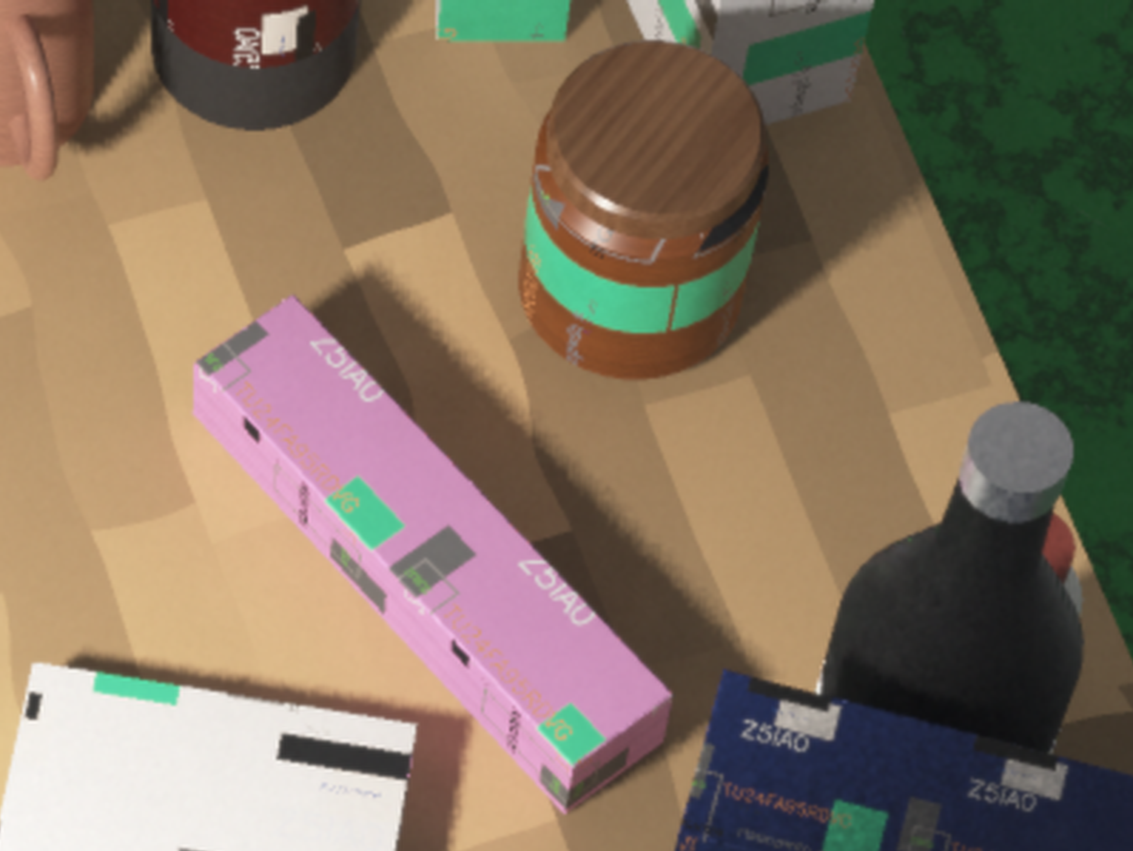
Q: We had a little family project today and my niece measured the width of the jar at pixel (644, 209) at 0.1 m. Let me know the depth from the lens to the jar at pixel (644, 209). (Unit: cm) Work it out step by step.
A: Real size = 10.0 cm, as given
Edge pixels: (530, 187), (756, 232)
Size in pixels = √((756 - 530)² + (232 - 187)²) = 230 px
Focal length ≈ 5080 px
Distance = focal length × real size / size in pixels = 5080 × 10.0 / 230 = 220.9 cm
